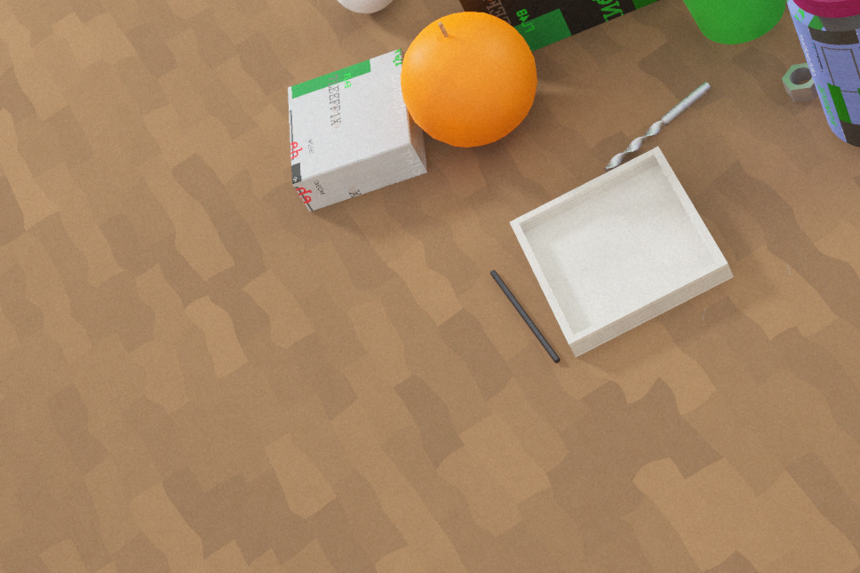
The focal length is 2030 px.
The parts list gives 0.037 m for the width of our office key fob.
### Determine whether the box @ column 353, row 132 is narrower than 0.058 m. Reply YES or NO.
NO.

